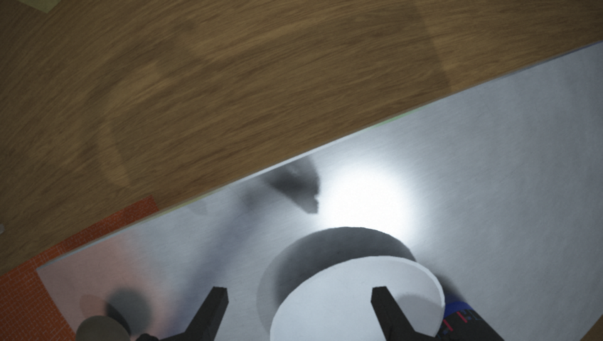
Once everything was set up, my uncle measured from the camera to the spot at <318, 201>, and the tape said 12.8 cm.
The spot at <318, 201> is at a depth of 12.8 cm.
